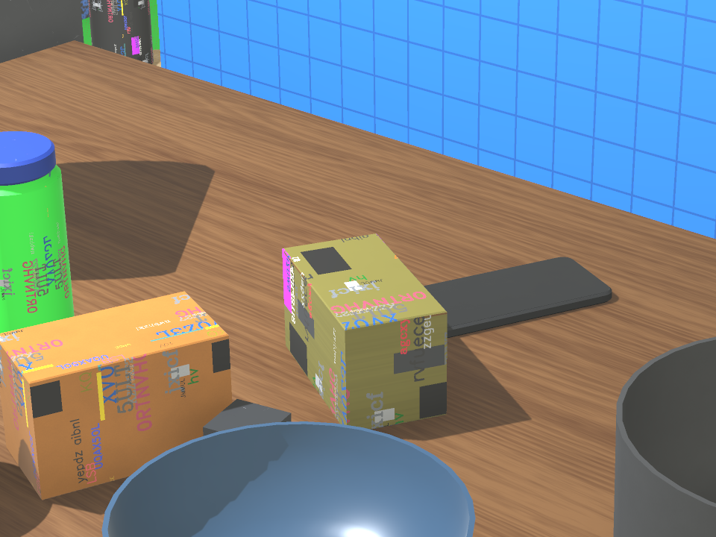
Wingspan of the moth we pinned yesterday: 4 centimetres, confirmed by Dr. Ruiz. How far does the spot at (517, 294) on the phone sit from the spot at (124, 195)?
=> Around 36.9 centimetres
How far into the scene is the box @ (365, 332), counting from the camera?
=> Around 109.9 centimetres
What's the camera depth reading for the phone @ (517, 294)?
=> Around 128 centimetres
